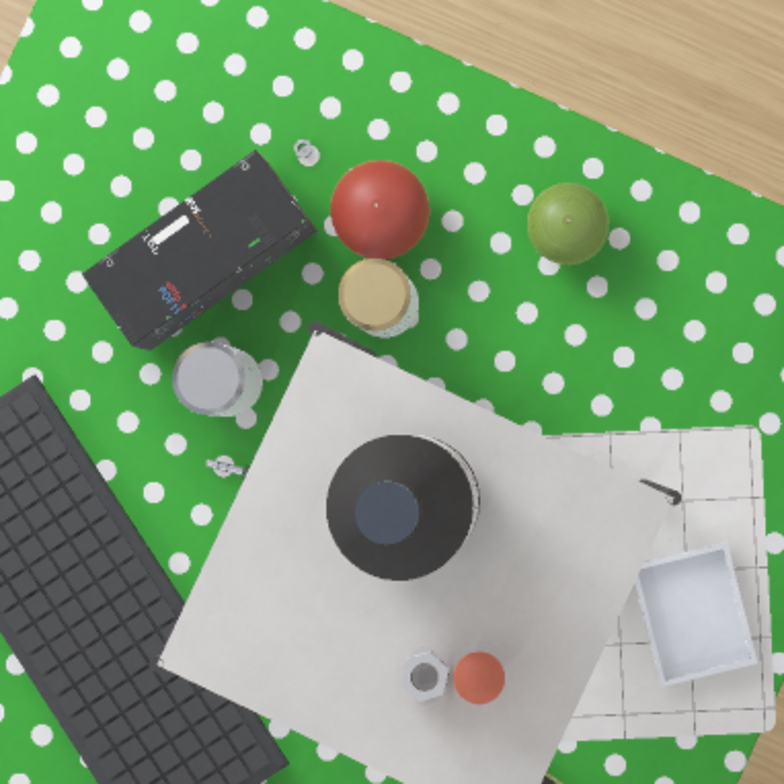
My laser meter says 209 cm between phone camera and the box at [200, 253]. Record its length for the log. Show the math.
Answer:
Depth ≈ 209.0 cm (from the question)
Edges: (112, 315), (285, 190)
Span in pixels = √((285 - 112)² + (315 - 190)²) = 213 px
Focal length ≈ 2820 px
Actual span = depth · span in pixels / focal length = 209.0 · 213 / 2820 = 15.8 cm
